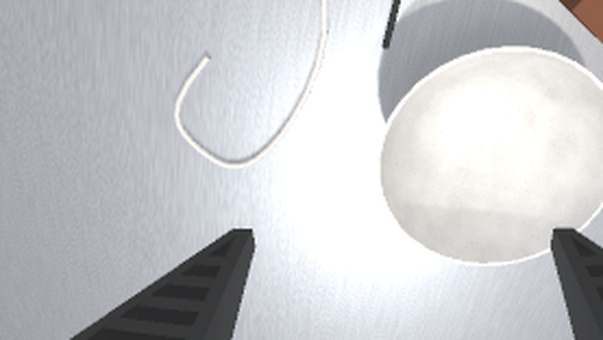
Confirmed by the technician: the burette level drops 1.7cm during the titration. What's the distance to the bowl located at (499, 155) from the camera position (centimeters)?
I'd estimate 43.8cm.
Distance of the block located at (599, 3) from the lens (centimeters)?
The block located at (599, 3) sits about 32.6cm away.
